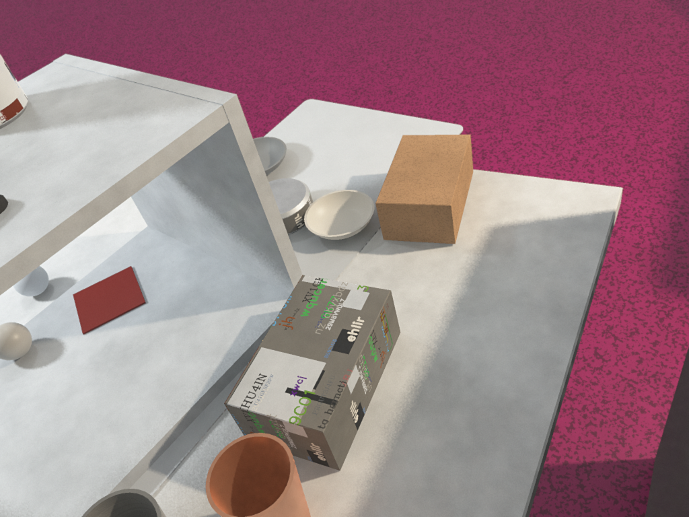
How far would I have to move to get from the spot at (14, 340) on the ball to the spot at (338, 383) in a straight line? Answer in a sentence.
That's roughly 15.3 inches.
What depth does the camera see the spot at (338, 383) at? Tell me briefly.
Looks like 20.3 inches.
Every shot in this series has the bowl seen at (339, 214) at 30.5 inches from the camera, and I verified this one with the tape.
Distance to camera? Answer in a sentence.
You said it's 30.5 inches.
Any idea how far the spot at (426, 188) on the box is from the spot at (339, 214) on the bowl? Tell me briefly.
5.3 inches
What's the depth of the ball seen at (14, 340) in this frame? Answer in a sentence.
The depth is 26.1 inches.
